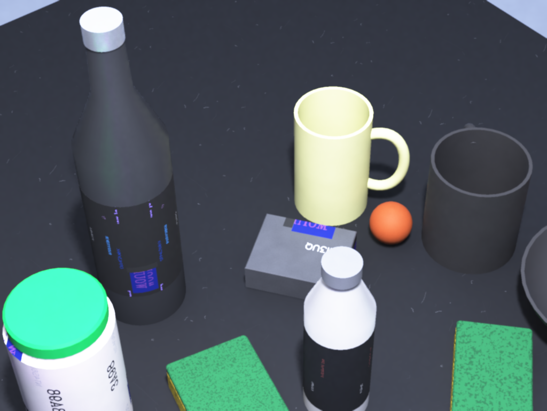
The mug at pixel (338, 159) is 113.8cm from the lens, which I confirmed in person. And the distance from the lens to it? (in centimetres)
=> 113.8cm, going by the figure you gave.
